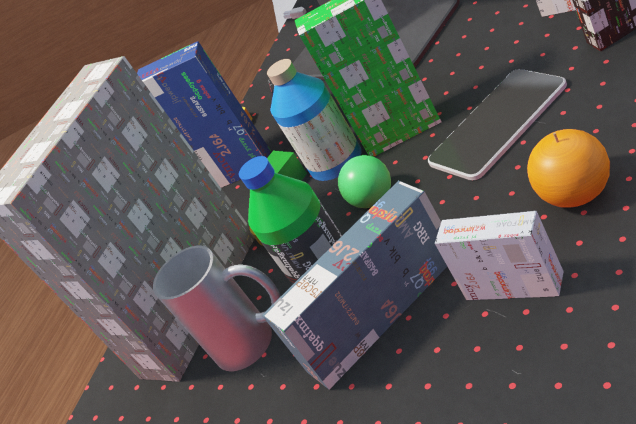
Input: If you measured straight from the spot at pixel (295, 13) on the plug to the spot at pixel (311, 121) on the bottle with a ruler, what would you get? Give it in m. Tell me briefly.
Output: That's roughly 0.449 metres.
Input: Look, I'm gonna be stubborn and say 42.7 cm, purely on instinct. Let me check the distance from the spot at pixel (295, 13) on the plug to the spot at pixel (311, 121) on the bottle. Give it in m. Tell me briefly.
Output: I'd say 0.449 metres.
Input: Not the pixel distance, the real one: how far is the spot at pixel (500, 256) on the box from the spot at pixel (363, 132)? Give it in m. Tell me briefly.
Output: I'd say 0.308 metres.
